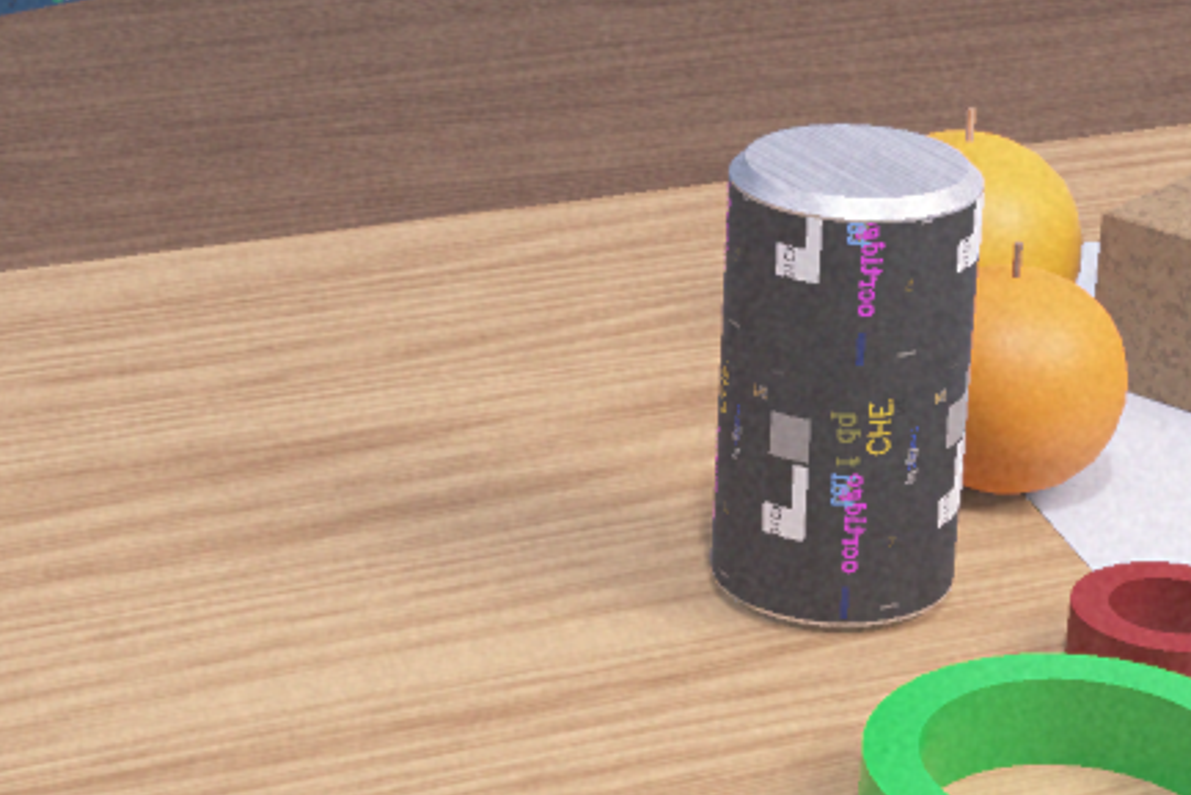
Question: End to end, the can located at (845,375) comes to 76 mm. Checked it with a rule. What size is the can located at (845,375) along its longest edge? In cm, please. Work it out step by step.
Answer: Physical size: about 7.6 cm (from the question)
So the length is 7.6 cm.
